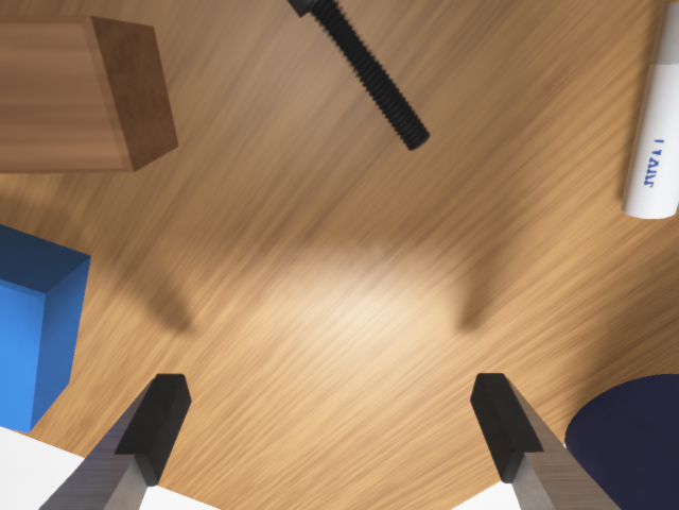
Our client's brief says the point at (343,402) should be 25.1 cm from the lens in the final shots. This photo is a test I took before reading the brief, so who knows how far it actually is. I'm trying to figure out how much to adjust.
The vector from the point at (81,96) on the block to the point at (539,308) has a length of 12.1 cm.
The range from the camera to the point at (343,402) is 12.8 cm.
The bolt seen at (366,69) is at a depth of 7.2 cm.
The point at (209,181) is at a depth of 8.9 cm.
